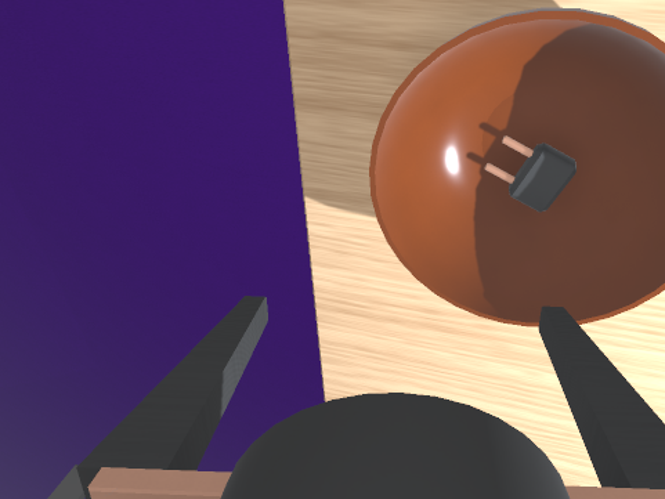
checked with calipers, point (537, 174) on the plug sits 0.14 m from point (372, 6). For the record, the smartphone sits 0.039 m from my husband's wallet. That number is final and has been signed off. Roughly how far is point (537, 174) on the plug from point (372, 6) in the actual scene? 0.14 m
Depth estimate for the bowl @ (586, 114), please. Approx. 0.298 m
